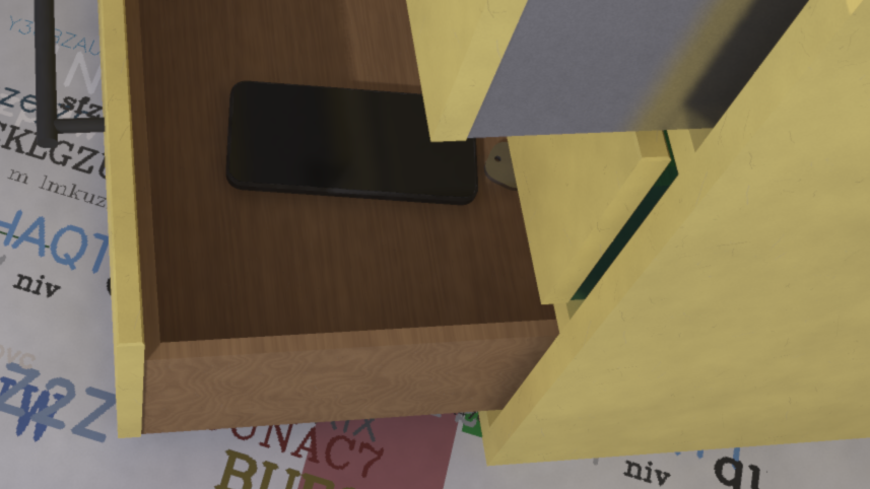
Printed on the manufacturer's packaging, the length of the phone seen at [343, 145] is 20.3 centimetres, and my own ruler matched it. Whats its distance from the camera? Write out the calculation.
True size = 20.3 cm (from the question)
Edges: (228, 134), (476, 151)
Apparent size = √((476 - 228)² + (151 - 134)²) = 249 px
Focal length ≈ 1380 px
Distance from the camera = focal length · true size / apparent size = 1380 · 20.3 / 249 = 112.5 cm
